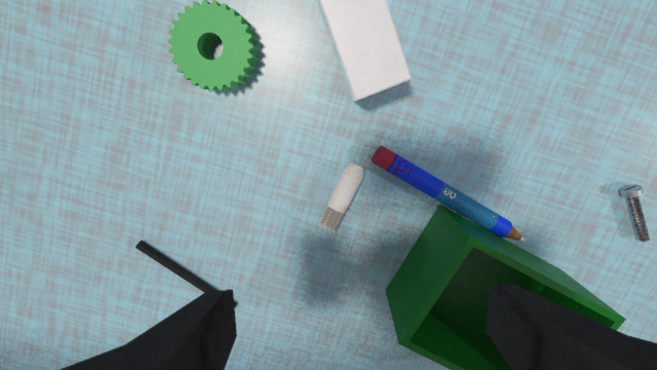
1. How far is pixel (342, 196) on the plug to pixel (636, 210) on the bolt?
191 mm
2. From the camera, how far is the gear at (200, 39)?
208 mm
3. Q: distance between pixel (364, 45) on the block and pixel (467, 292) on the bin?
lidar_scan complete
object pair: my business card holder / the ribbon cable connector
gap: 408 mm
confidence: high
182 mm
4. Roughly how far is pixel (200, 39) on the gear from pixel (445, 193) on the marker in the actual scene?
173 mm
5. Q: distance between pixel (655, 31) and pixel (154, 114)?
313 mm
